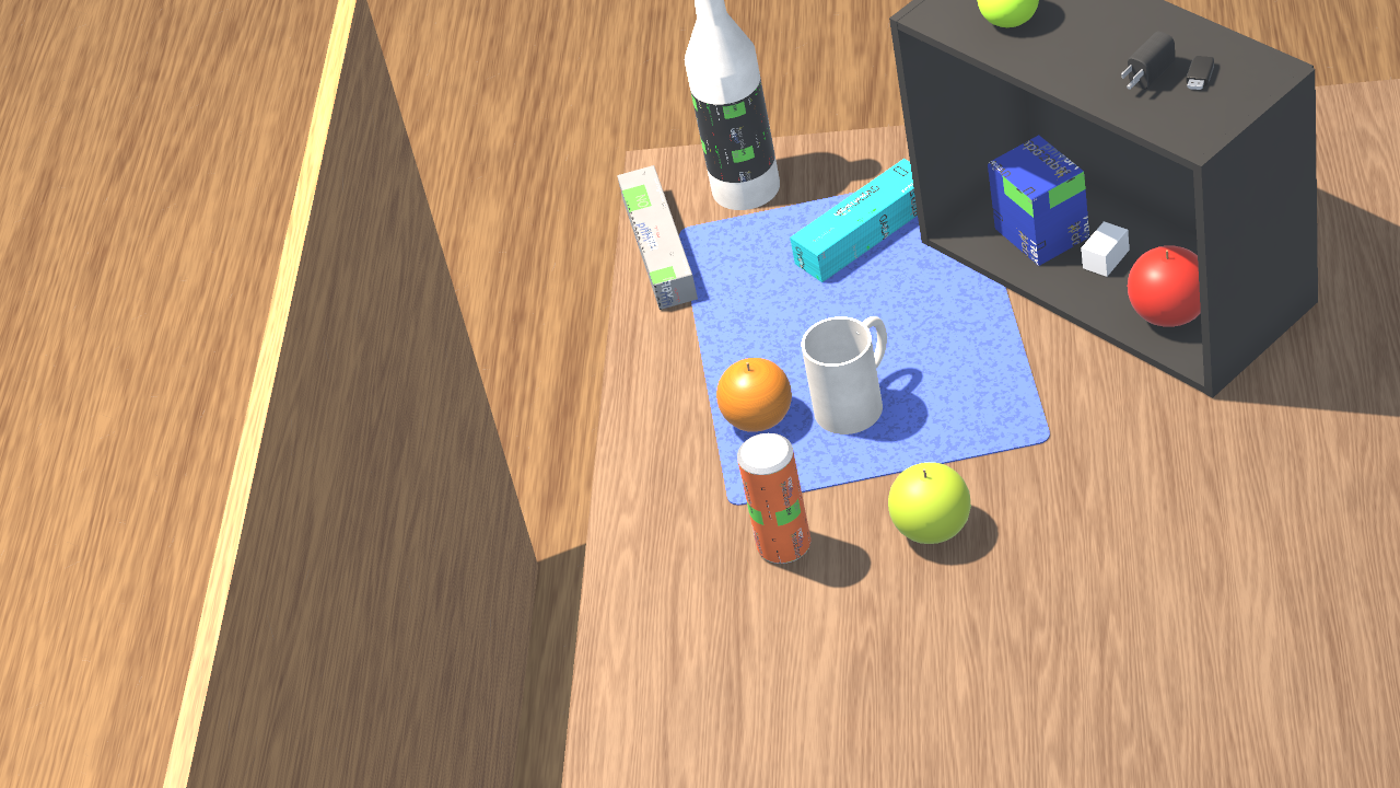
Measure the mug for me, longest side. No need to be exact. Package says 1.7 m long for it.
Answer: 1.7 m can't be right. It looks like about 0.1 m.
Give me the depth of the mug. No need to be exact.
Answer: 2.8 m
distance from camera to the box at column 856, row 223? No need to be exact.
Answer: 3 m
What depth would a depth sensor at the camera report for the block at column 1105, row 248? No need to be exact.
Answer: 2.9 m
